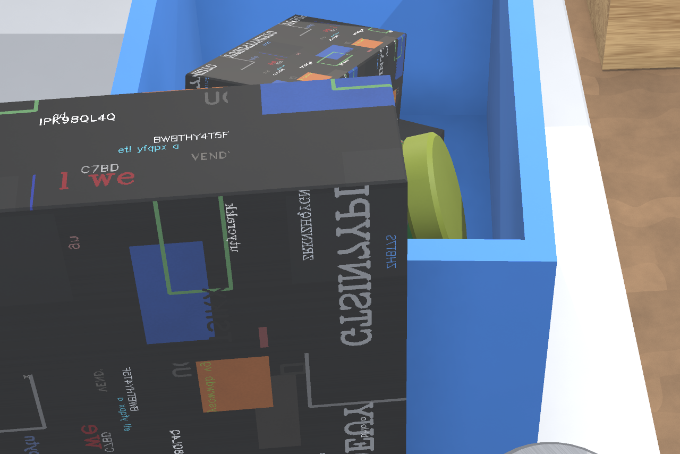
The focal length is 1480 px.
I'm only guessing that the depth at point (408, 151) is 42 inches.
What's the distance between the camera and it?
approx. 25.3 inches
